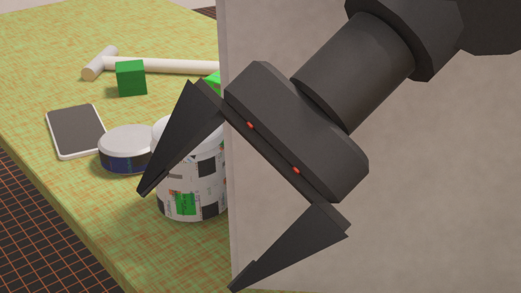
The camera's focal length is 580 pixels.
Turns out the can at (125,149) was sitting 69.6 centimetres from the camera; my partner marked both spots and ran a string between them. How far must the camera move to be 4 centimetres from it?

65.6 centimetres

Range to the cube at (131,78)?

88.5 centimetres

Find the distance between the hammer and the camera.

96.5 centimetres

